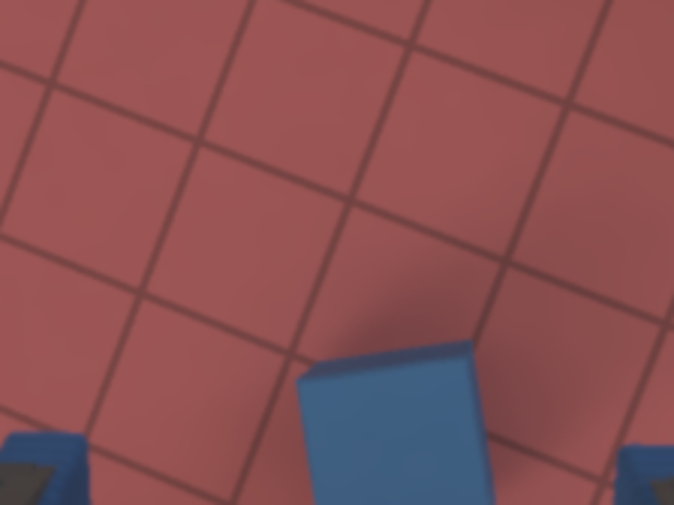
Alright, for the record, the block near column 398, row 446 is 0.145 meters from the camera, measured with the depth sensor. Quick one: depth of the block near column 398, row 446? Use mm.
145 mm
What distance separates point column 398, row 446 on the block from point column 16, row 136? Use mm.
67 mm
